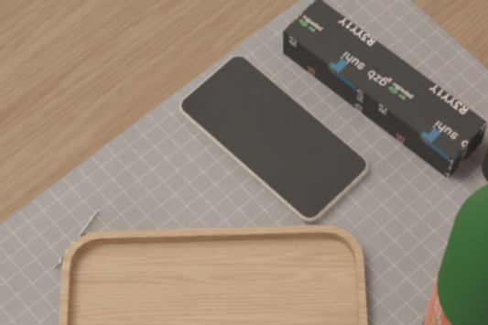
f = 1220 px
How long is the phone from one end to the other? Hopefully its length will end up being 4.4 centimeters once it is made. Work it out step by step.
Distance: about 102.5 cm
Opposite edges: (207, 78), (342, 197)
Span in the image = sqrt((342 - 207)^2 + (197 - 78)^2) = 180 px
Actual span = distance * span in the image / focal length = 102.5 * 180 / 1220 = 15.1 cm
